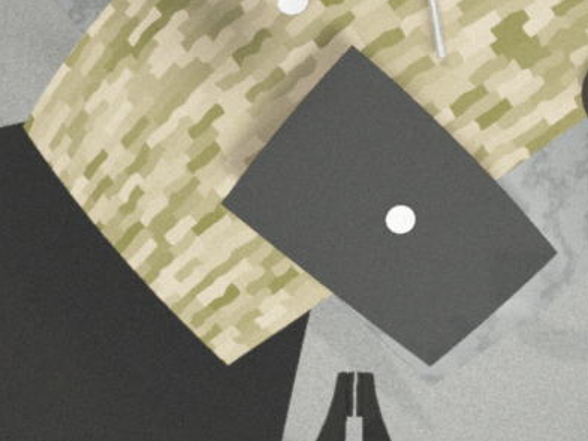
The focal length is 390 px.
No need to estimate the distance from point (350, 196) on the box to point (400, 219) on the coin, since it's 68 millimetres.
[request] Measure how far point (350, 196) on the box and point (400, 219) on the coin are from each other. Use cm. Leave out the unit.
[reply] 6.8
